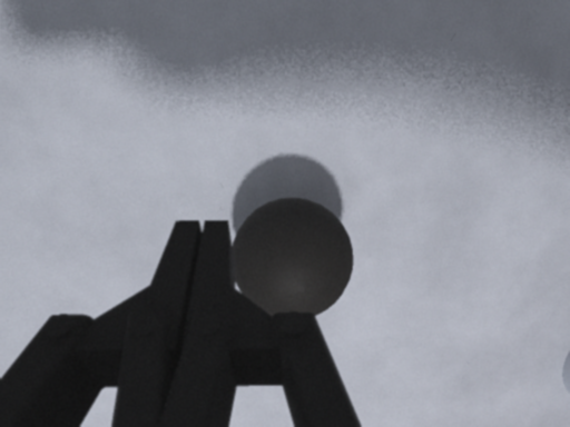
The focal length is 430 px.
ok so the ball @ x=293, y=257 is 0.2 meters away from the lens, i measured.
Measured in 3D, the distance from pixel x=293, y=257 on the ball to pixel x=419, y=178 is 0.11 meters.
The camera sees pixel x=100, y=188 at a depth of 0.24 meters.
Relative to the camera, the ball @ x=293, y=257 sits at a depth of 0.2 meters.
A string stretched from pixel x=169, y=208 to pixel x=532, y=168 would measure 0.23 meters.
